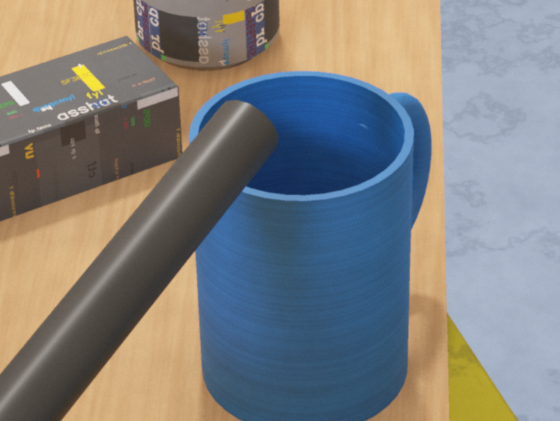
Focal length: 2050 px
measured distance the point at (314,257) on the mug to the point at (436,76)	247 mm
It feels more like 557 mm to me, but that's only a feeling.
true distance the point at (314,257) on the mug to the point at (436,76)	247 mm
